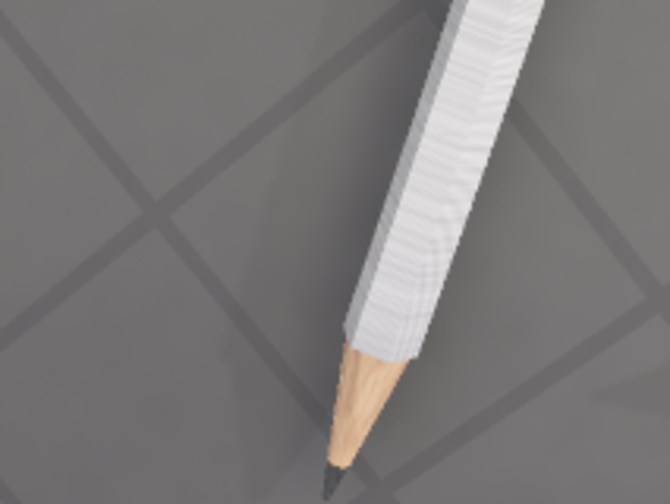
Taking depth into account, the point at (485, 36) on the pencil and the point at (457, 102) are 0.9 cm apart.
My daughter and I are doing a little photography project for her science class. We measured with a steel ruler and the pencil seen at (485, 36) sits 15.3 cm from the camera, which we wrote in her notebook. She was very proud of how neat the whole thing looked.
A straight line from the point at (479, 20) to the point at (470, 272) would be 3.6 cm long.
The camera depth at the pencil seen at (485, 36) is 15.3 cm.
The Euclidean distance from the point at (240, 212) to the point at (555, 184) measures 4.3 cm.
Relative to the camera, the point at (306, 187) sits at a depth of 17.7 cm.
